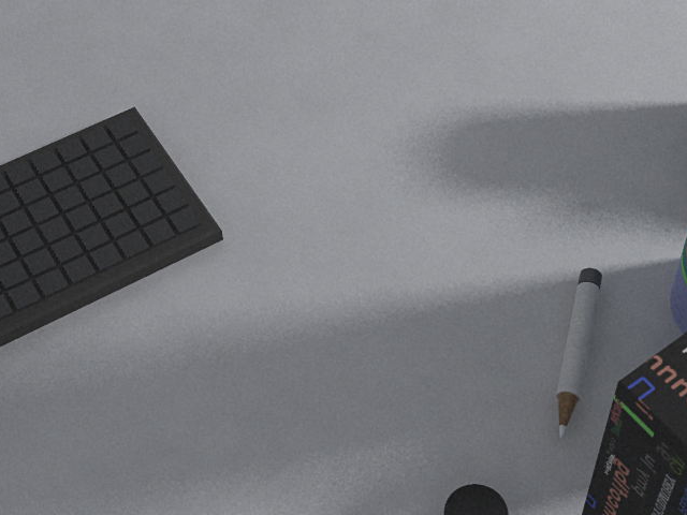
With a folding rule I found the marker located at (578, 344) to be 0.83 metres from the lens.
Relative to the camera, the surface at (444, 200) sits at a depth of 0.92 metres.
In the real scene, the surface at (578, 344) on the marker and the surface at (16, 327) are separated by 0.35 metres, point to point.
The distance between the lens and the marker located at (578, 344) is 0.83 metres.
